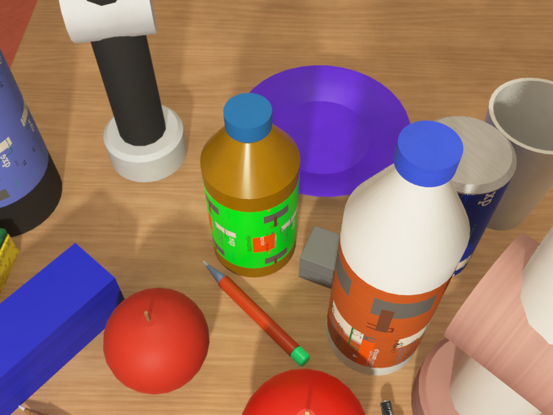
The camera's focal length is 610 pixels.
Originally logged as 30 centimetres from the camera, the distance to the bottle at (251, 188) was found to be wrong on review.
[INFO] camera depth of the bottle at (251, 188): 39 centimetres
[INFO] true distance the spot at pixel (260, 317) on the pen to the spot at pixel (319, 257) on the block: 6 centimetres
